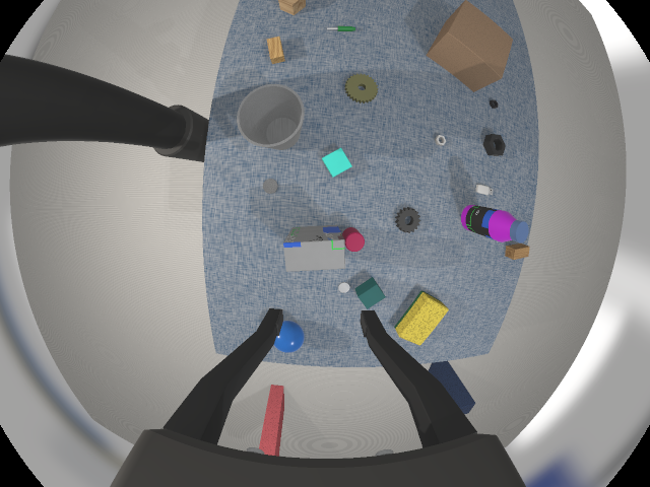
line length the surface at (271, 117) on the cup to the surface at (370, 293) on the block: 0.306 meters
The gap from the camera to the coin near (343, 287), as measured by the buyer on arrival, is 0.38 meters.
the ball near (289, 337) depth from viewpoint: 0.346 meters
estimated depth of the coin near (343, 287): 0.38 meters
